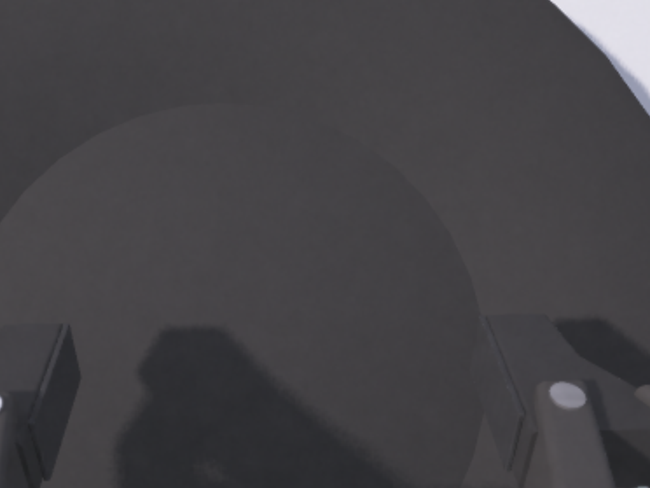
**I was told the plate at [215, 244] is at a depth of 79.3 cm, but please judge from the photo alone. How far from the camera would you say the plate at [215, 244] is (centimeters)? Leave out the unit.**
14.1

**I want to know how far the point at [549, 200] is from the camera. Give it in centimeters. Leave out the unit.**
14.1

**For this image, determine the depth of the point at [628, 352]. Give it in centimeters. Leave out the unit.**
13.9

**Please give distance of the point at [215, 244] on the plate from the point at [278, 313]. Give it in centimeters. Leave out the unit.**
1.9

